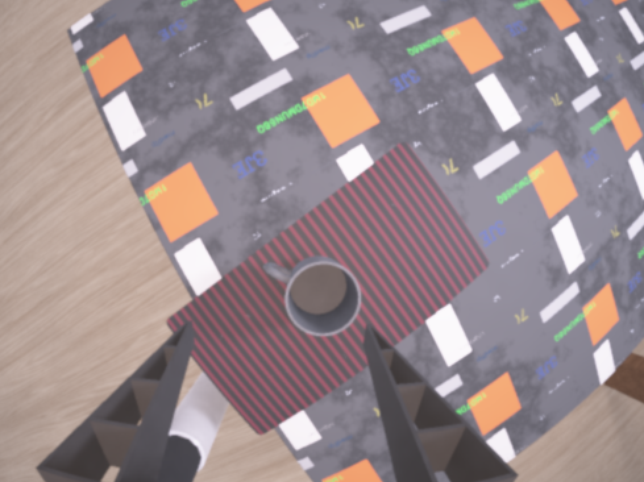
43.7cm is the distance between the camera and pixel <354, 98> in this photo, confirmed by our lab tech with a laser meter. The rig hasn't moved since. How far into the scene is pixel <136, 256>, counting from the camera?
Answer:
103.1cm
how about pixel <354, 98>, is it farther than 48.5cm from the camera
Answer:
nope
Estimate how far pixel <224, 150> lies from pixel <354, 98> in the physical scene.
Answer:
17.4cm
